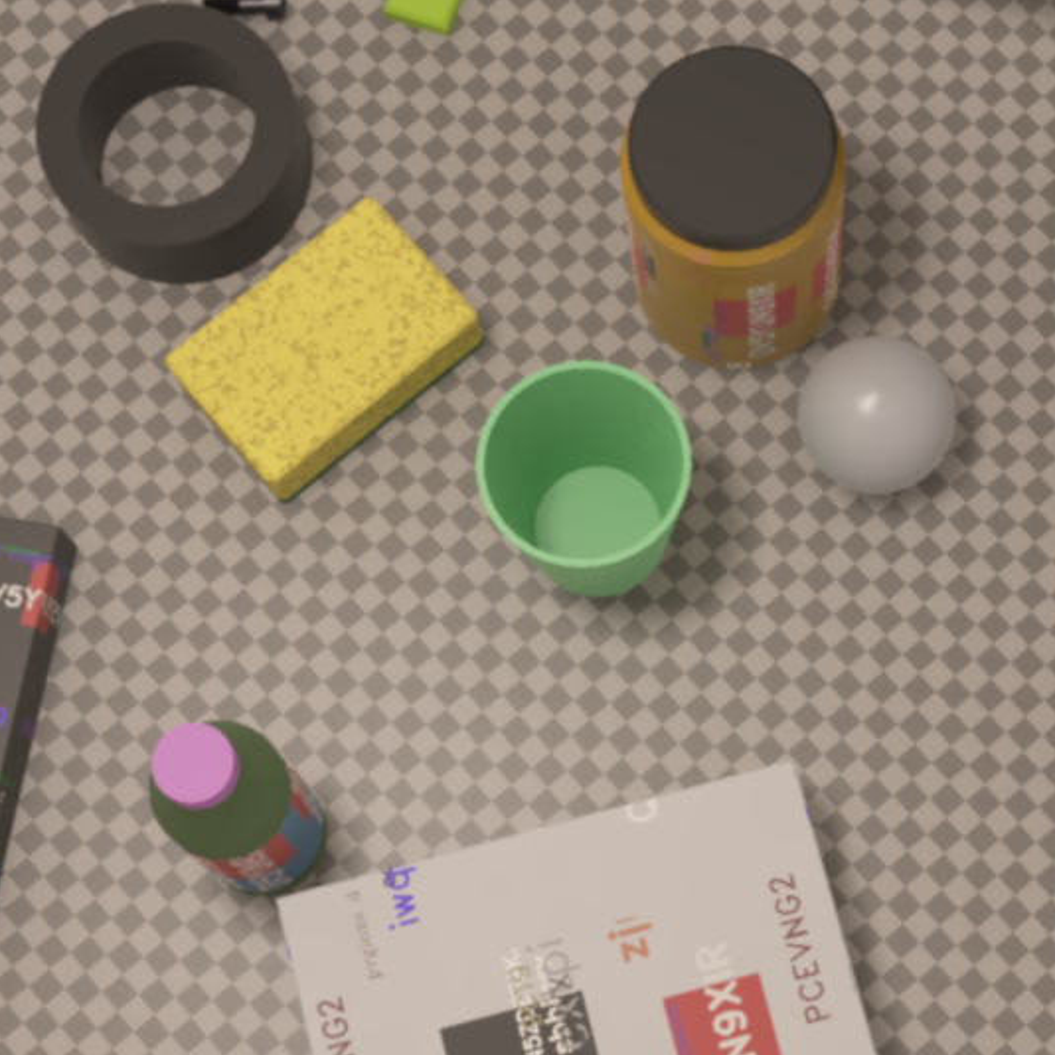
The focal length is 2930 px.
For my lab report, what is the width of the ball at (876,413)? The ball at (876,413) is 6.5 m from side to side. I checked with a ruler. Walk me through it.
6.5 m can't be right, so I'll go by the picture.
Distance ≈ 122.1 cm
Edges: (799, 414), (955, 414)
Apparent size = 955 − 799 = 156 px
True size = distance × apparent size ÷ focal length = 122.1 × 156 ÷ 2930 = 6.5 cm
